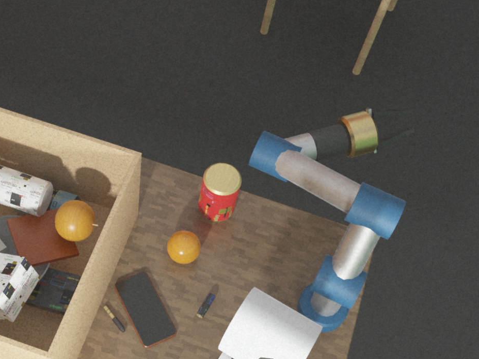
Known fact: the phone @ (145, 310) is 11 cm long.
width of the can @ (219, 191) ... 5 cm.
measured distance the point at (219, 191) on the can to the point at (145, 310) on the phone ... 20 cm.
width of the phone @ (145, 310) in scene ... 5 cm.
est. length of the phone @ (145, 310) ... 11 cm.
